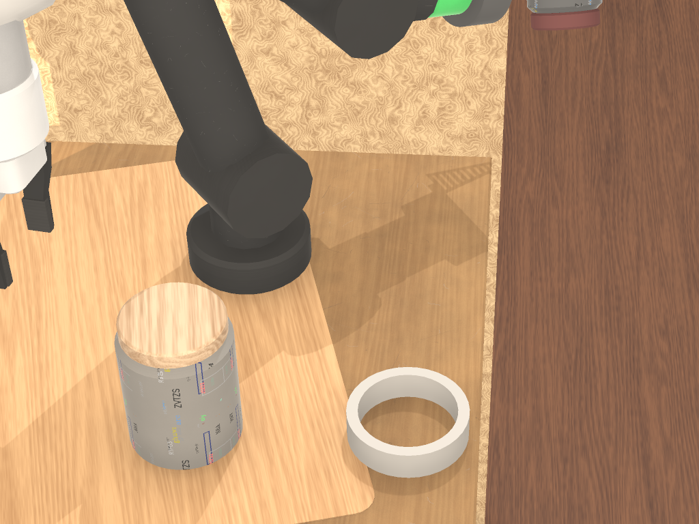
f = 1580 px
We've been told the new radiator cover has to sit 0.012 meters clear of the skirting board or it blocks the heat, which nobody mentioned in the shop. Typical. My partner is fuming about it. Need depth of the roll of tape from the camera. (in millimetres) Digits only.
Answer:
1156
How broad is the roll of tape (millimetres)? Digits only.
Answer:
92
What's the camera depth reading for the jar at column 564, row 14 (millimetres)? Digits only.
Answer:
1373
